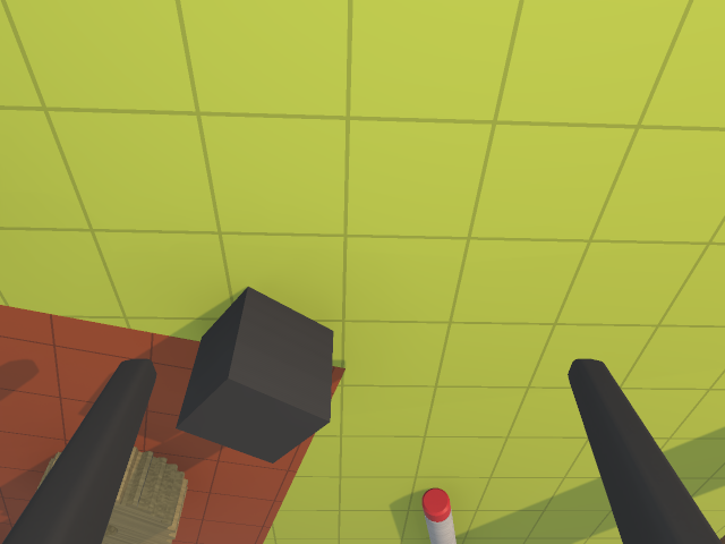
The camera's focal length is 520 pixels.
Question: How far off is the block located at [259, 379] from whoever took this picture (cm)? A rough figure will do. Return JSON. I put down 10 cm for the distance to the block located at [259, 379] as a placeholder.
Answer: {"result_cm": 13}

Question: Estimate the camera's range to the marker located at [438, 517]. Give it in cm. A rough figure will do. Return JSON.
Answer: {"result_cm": 23}

